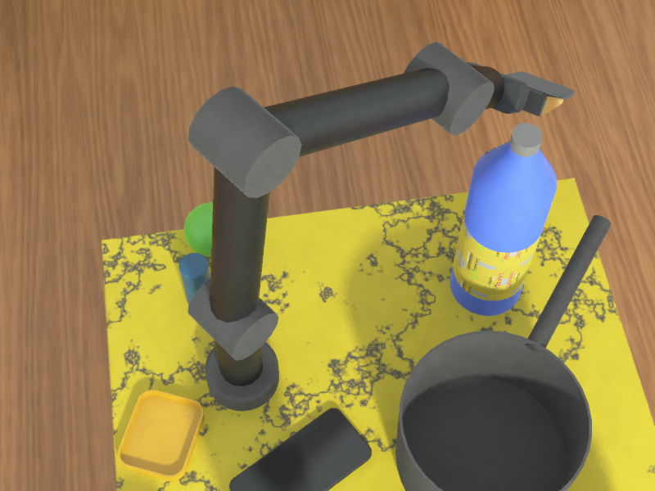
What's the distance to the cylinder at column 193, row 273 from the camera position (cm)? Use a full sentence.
In camera coordinates, the cylinder at column 193, row 273 has a depth of 123.8 centimeters.
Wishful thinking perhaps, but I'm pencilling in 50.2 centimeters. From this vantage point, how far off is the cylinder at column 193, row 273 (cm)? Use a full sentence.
The depth of the cylinder at column 193, row 273 is 123.8 centimeters.
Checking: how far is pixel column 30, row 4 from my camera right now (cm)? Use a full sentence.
Measured from the camera, pixel column 30, row 4 is 250.4 centimeters away.
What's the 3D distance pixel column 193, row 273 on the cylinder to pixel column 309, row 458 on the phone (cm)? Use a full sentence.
Between pixel column 193, row 273 on the cylinder and pixel column 309, row 458 on the phone, the distance is 24.7 centimeters.
